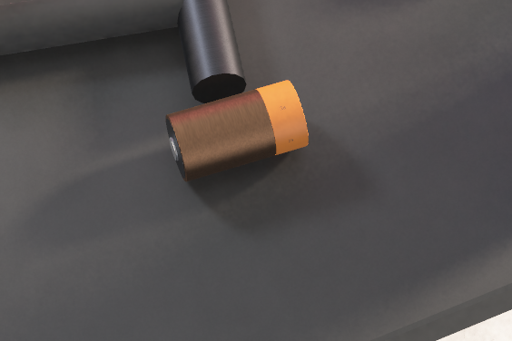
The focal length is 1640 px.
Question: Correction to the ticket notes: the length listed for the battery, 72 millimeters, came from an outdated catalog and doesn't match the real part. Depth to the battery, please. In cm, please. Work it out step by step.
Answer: Actual size ≈ 6.4 cm
Endpoints: (171, 149), (303, 110)
Apparent size = √((303 - 171)² + (149 - 110)²) = 138 px
Distance = focal length · actual size / apparent size = 1640 · 6.4 / 138 = 76.1 cm
